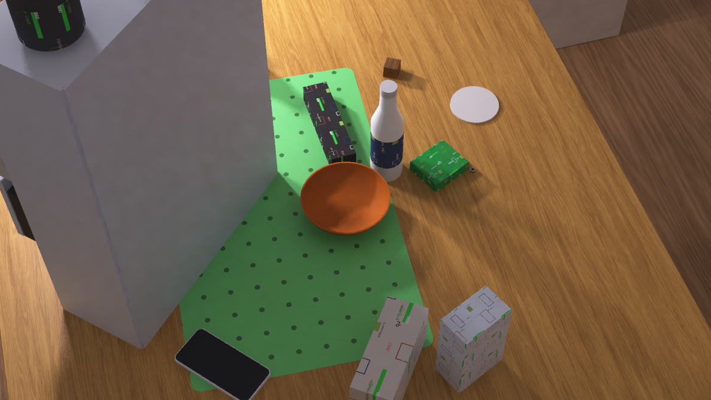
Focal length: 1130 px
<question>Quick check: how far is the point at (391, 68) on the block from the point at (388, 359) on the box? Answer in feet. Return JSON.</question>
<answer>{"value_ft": 2.3}</answer>
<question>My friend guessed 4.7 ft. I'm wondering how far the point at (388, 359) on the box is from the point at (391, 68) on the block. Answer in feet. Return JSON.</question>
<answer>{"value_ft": 2.3}</answer>
